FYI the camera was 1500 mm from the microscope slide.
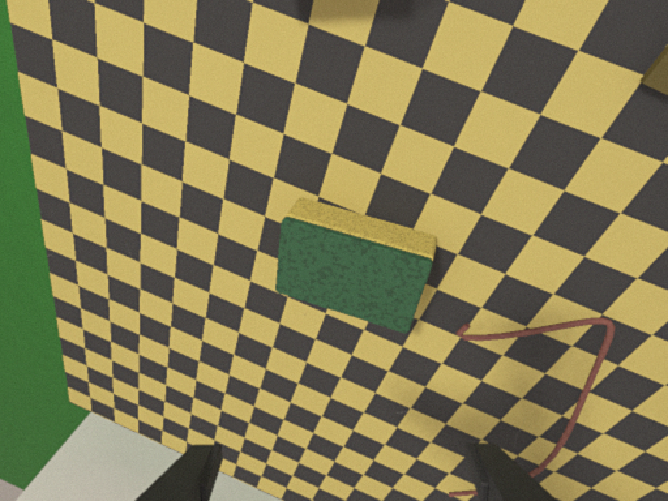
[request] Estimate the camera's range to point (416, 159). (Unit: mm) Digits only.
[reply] 274
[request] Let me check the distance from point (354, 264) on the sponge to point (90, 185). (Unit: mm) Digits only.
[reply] 228
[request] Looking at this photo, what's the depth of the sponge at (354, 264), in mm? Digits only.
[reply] 289
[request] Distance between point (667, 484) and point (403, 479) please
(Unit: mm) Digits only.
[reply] 224
